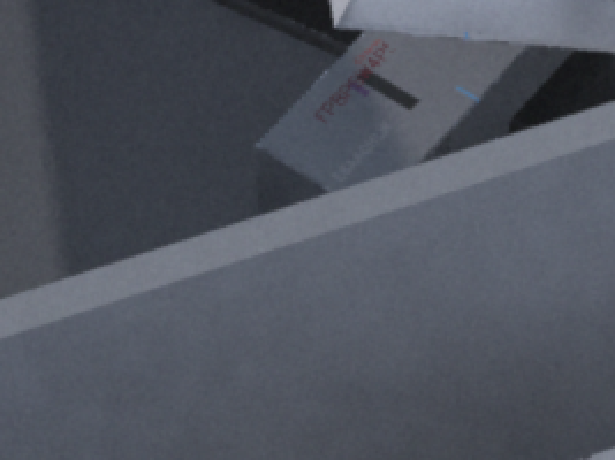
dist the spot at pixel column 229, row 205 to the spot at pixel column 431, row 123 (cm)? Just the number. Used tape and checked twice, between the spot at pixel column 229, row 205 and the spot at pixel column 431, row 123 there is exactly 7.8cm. 7.8
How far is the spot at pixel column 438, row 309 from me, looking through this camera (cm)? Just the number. 87.2
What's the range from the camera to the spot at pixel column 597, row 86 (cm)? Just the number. 104.6
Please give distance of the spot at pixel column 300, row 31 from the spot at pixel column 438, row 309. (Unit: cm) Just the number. 21.6
